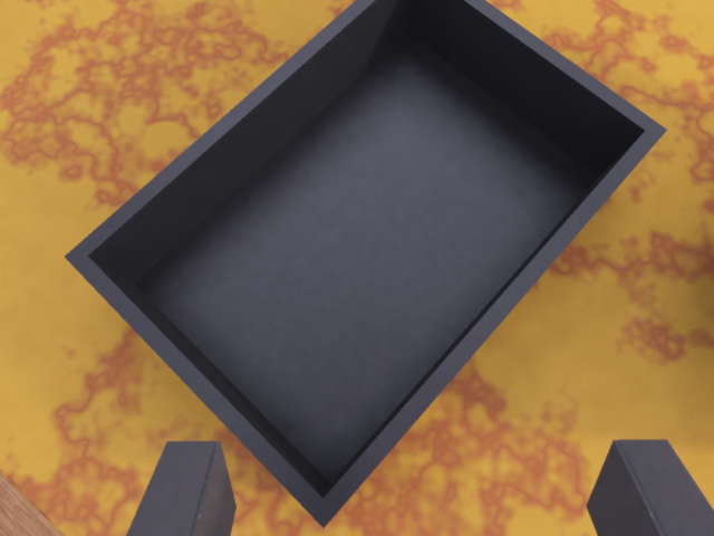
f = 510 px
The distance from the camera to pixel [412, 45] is 11 inches.
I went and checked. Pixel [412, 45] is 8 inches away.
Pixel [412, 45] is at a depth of 8 inches.
